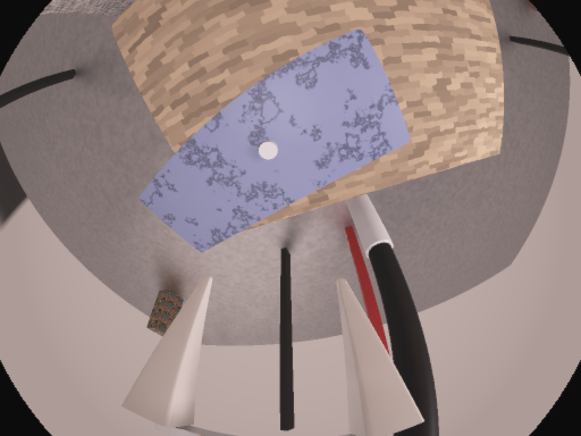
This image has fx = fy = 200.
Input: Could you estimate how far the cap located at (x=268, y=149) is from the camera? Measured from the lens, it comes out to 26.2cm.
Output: 26.2cm
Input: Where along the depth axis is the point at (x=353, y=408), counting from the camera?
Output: 4.8cm
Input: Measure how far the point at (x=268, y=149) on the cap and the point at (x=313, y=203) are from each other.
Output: 12.3cm
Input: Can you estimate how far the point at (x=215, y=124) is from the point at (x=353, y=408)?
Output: 30.7cm
